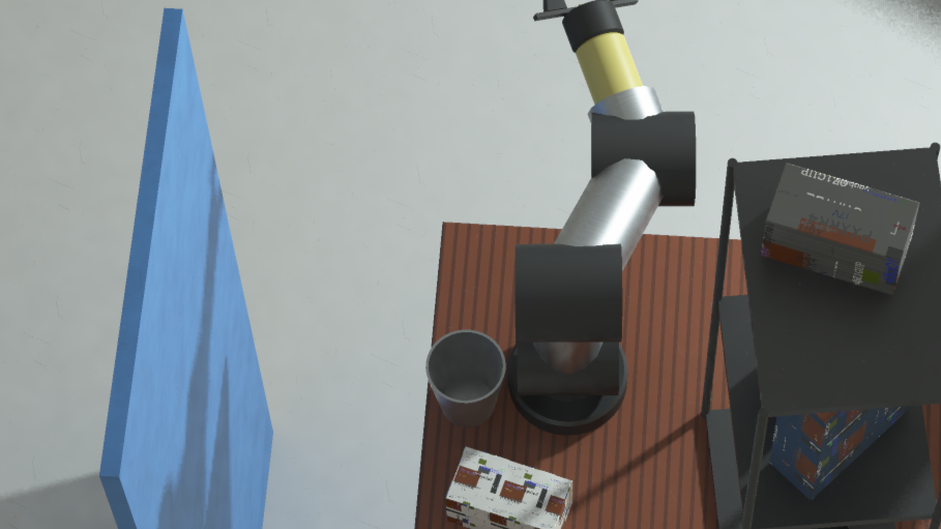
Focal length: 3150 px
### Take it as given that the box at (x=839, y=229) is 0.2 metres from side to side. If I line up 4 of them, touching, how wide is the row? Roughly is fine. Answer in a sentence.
That comes to 0.8 metres.

